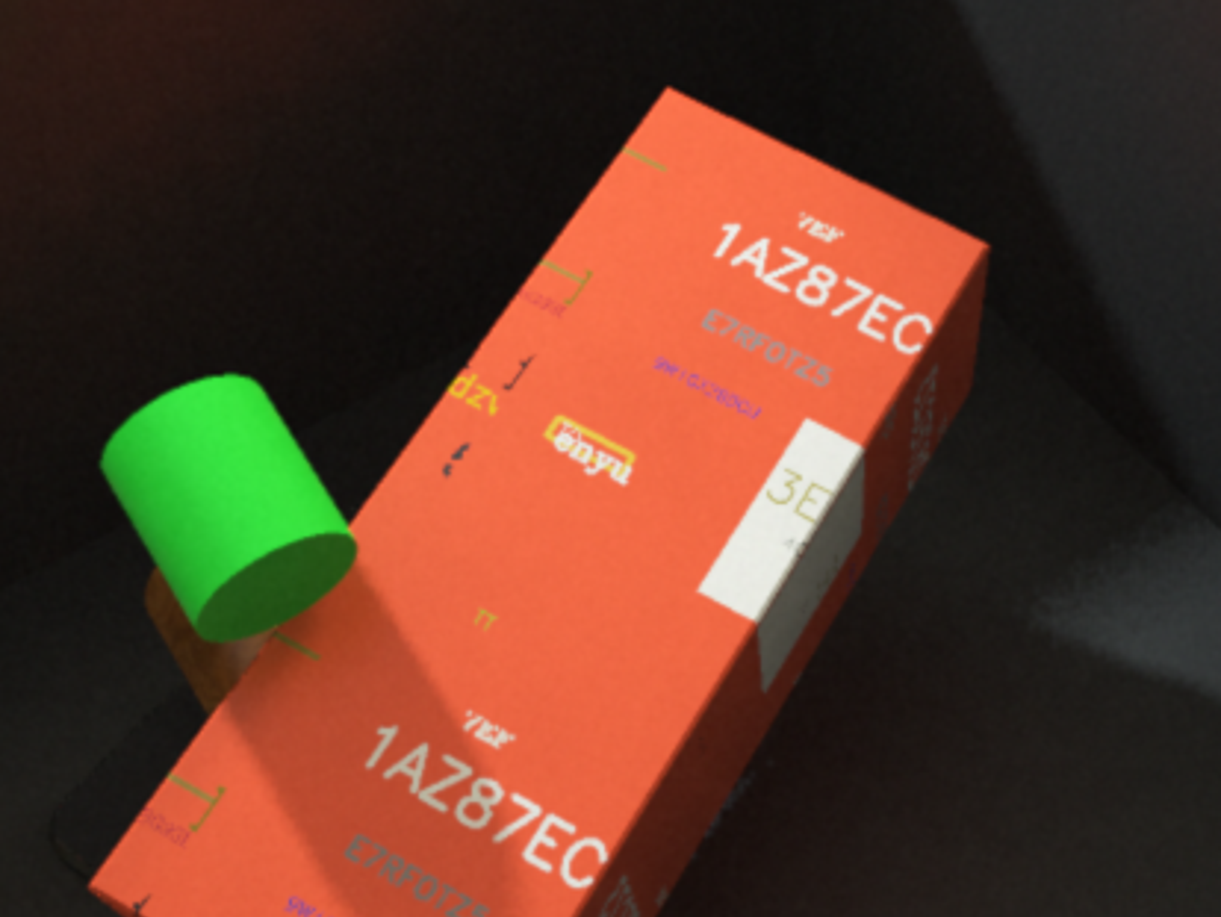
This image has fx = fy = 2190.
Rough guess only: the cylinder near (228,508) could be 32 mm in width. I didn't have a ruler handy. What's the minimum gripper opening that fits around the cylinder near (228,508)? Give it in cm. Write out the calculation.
Depth: about 36.4 cm
Edge pixels: (150, 552), (305, 461)
Size in pixels = sqrt((305 - 150)^2 + (552 - 461)^2) = 180 px
Real size = depth * size in pixels / focal length = 36.4 * 180 / 2190 = 3.0 cm
